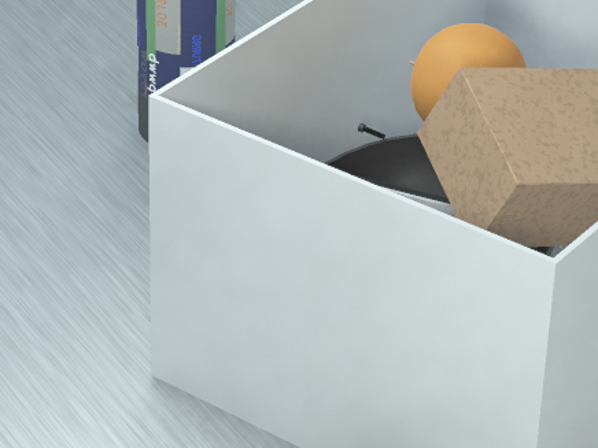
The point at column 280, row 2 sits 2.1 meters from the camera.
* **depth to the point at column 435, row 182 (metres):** 1.7
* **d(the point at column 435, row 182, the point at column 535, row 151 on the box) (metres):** 0.2
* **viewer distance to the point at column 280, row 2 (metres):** 2.1
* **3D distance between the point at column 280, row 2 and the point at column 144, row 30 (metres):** 0.3
